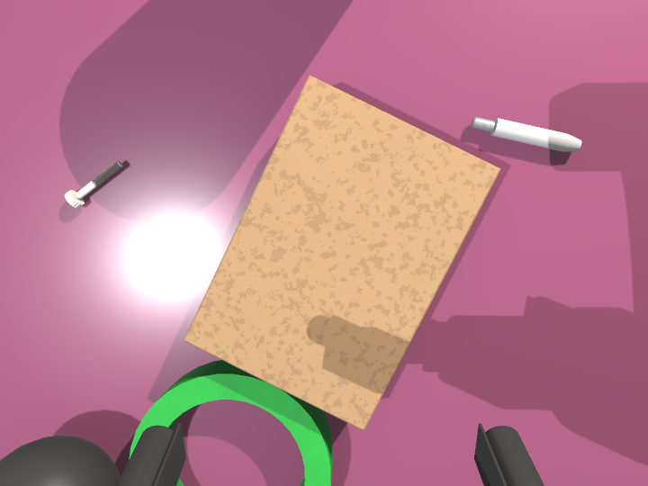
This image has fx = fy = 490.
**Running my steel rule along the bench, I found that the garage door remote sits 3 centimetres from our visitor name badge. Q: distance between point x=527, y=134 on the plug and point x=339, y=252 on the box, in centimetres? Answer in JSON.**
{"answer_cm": 10.9}

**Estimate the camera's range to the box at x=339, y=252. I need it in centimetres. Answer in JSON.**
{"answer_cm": 22.1}

